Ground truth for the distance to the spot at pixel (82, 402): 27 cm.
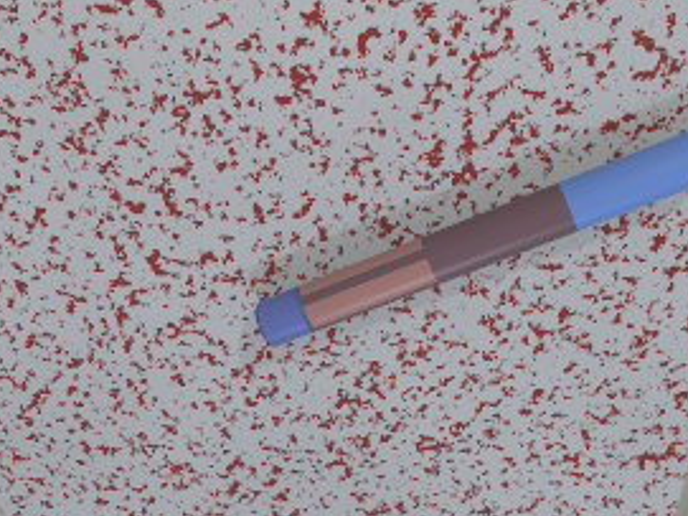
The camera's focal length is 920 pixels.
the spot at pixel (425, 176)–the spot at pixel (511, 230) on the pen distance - 2.5 cm.
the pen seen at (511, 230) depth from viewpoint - 22.9 cm.
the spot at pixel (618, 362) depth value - 26.8 cm.
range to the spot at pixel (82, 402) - 27 cm.
